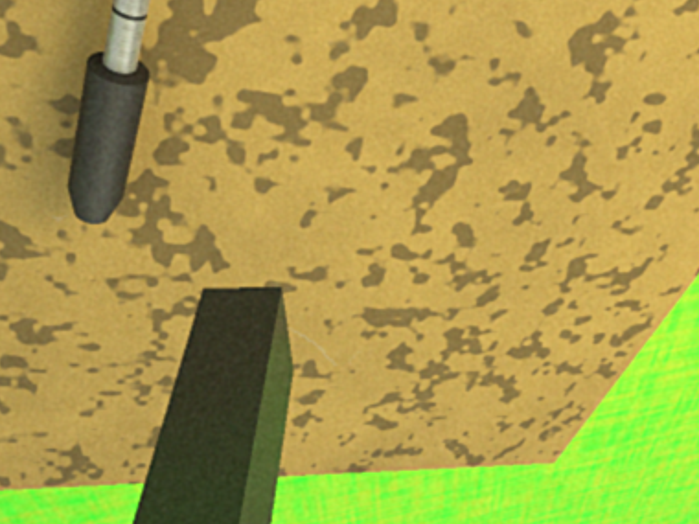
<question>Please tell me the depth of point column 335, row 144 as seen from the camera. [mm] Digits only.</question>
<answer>196</answer>
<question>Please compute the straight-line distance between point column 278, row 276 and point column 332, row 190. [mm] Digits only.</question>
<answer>33</answer>
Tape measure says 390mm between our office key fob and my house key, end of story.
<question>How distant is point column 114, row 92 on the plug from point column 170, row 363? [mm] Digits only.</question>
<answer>101</answer>
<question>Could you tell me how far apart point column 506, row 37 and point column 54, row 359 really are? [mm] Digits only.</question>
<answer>149</answer>
